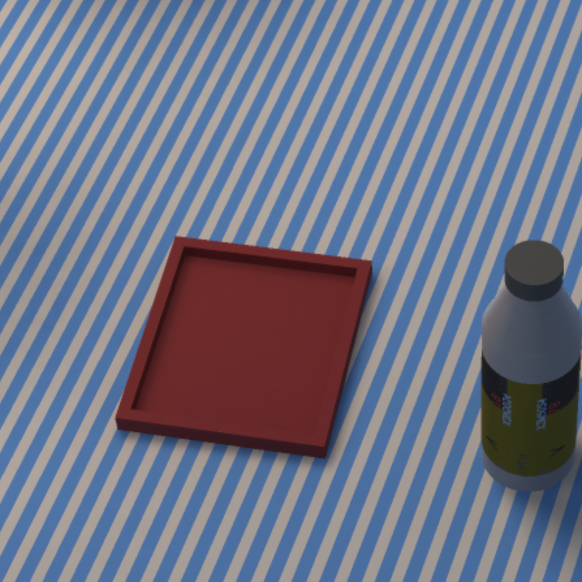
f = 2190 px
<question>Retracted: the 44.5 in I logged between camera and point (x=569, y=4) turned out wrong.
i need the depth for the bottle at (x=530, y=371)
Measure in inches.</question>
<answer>44.4 in</answer>
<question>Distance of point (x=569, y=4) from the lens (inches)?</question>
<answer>57.4 in</answer>
